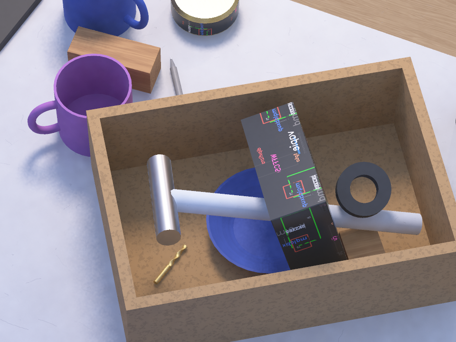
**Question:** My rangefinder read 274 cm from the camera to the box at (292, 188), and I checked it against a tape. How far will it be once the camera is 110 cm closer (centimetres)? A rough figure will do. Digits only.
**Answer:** 164

